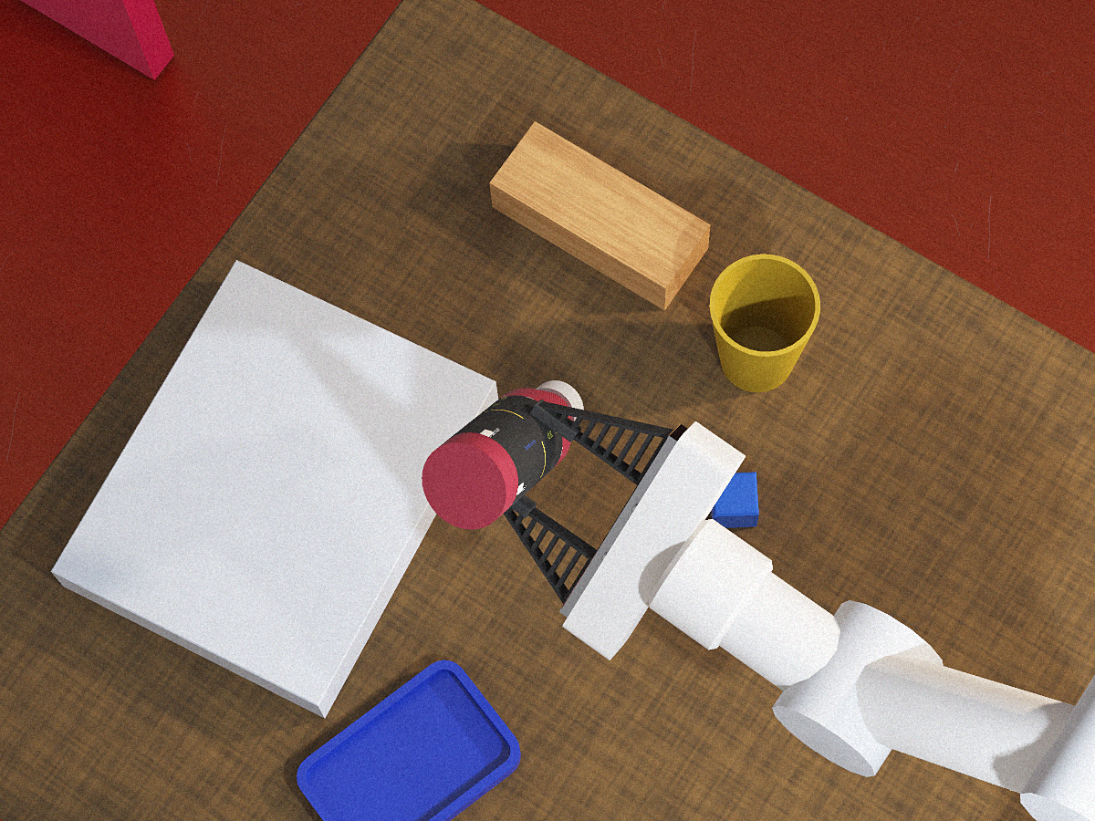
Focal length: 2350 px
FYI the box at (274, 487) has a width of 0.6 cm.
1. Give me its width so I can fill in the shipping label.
Roughly 18.7 cm. The 0.6 cm figure must have the wrong number or unit.
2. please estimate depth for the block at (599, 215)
146.8 cm
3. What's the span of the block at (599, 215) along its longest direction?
13.6 cm
